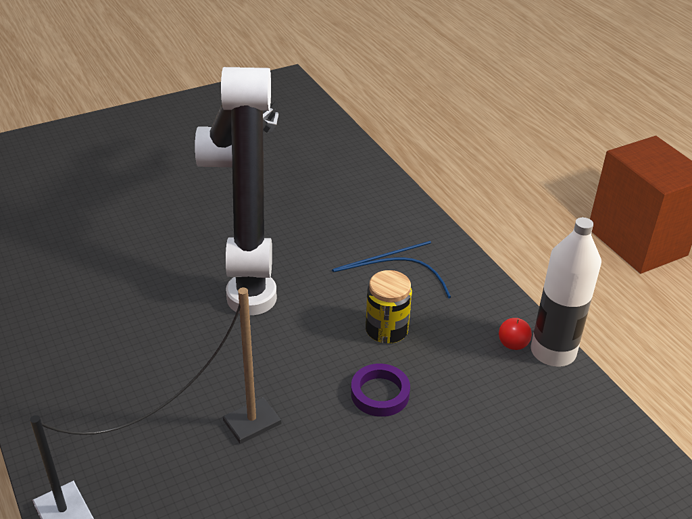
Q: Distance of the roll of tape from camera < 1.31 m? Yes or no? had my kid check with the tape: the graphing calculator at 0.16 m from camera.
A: No.
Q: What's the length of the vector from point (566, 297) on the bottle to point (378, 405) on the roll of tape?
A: 0.38 m.
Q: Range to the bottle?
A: 1.61 m.
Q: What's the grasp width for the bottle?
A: 0.09 m.
